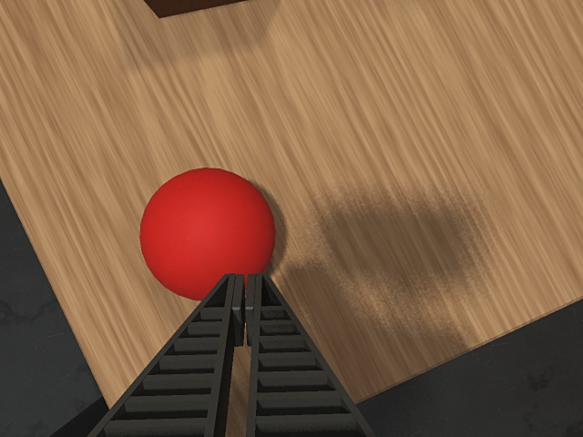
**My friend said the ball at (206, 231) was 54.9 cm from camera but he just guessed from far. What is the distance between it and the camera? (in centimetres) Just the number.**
17.6

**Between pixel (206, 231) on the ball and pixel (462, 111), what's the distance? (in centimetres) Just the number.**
13.3

